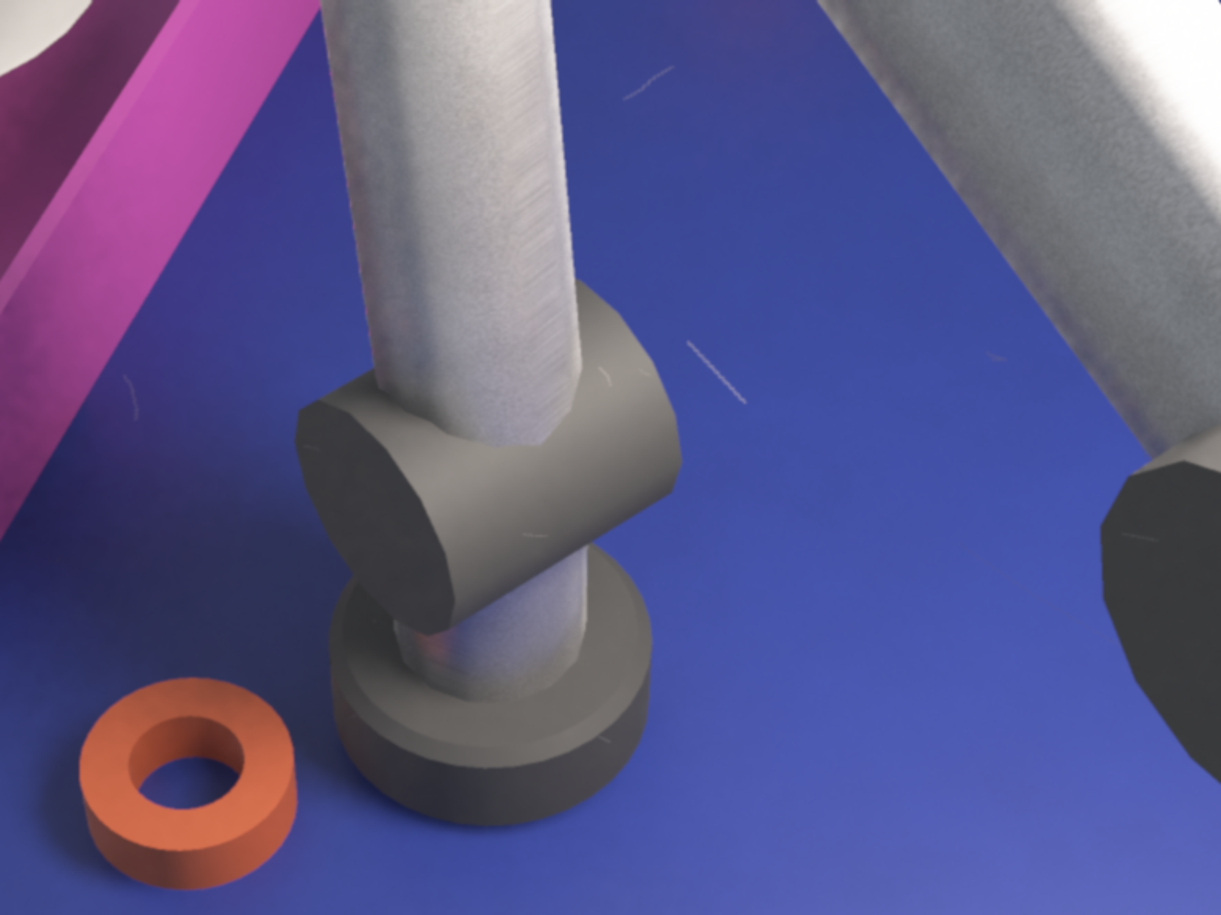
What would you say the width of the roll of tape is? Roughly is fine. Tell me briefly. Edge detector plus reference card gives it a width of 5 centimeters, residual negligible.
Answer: According to the information above, 5 centimeters.
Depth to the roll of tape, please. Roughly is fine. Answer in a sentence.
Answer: The depth is 76 centimeters.
